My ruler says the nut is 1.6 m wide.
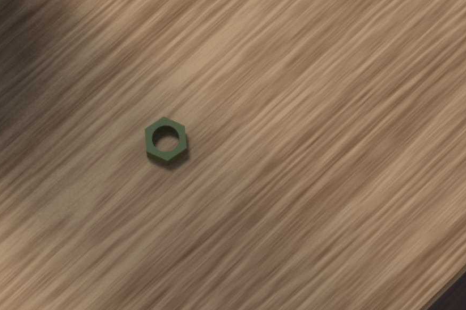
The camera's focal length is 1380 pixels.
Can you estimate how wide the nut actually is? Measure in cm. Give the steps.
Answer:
1.6 m can't be right, so I'll go by the picture.
Depth ≈ 54.9 cm
Endpoints: (146, 143), (185, 139)
Size in the image = sqrt((185 - 146)^2 + (143 - 139)^2) = 39 px
True size = depth * size in the image / focal length = 54.9 * 39 / 1380 = 1.6 cm
